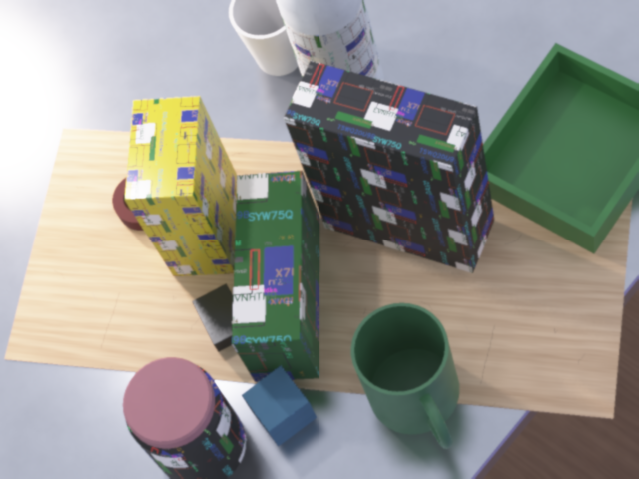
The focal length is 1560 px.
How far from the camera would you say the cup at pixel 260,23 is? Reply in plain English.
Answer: It's 154 cm away.
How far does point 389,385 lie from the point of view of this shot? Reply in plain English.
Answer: Roughly 139 cm.
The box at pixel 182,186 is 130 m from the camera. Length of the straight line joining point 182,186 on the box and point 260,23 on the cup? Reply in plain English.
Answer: Straight line: 28 cm.
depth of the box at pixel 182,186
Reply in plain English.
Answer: That 130 m doesn't fit this picture. I'd estimate 132 cm.
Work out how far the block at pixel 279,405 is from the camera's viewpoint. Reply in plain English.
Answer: 135 cm from the camera.
